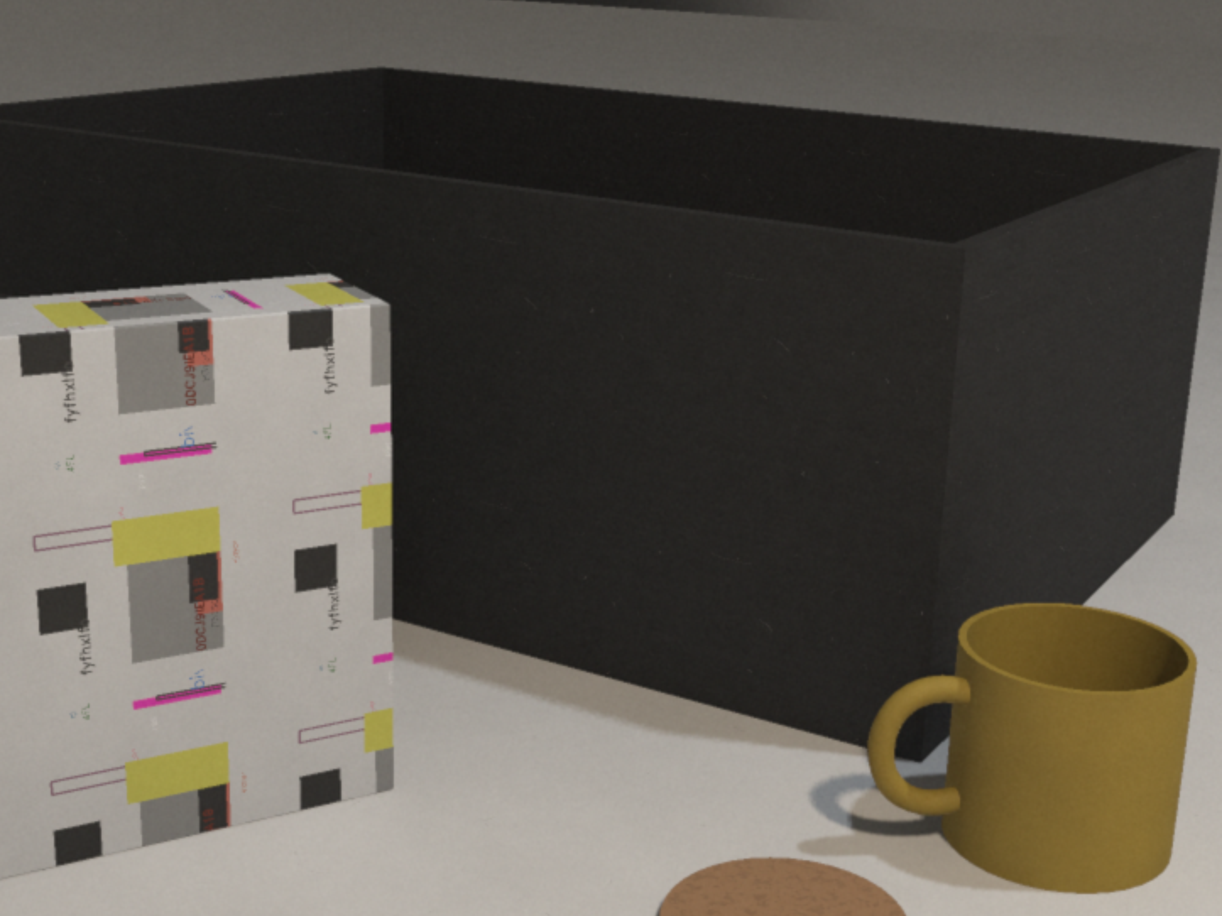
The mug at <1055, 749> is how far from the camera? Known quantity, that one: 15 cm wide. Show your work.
Real size: about 15.0 cm (from the question)
Edge pixels: (874, 722), (1182, 763)
Apparent size = sqrt((1182 - 874)^2 + (763 - 722)^2) = 311 px
Focal length: about 1840 px
Depth = focal length * real size / apparent size = 1840 * 15.0 / 311 = 88.7 cm
